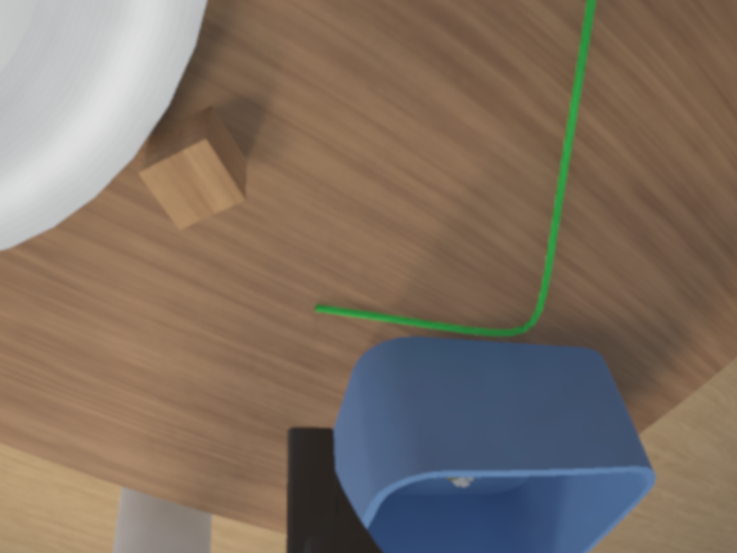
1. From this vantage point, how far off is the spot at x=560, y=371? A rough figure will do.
0.32 m
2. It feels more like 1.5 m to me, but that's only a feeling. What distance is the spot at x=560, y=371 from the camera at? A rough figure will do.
0.32 m
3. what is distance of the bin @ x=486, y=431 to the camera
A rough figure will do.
0.27 m
